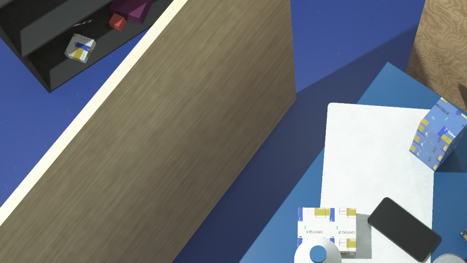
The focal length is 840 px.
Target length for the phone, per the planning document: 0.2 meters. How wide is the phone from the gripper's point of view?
roughly 0.07 meters
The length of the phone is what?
roughly 0.15 meters
